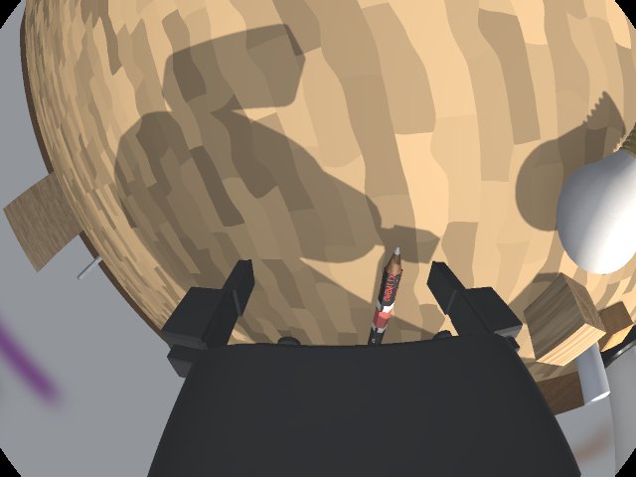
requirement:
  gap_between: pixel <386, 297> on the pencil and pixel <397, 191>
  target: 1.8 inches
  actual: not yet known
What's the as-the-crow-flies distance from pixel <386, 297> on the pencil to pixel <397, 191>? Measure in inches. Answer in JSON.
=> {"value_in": 2.4}
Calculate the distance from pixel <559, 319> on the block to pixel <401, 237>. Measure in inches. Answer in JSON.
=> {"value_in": 4.3}
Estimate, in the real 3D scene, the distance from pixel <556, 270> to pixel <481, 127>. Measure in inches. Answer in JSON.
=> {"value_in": 4}
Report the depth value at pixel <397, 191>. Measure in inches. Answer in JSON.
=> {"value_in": 3.9}
